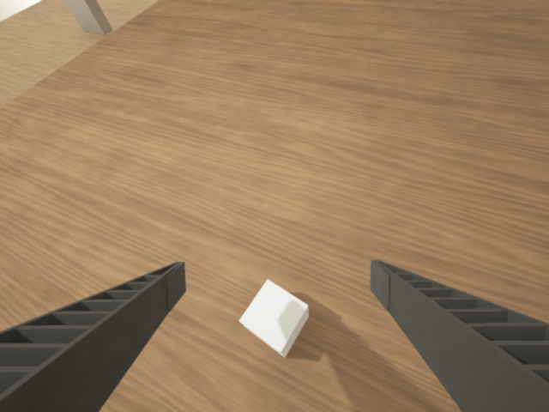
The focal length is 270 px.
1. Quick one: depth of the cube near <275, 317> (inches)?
7.3 inches
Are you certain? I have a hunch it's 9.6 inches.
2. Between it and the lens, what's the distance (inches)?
7.3 inches
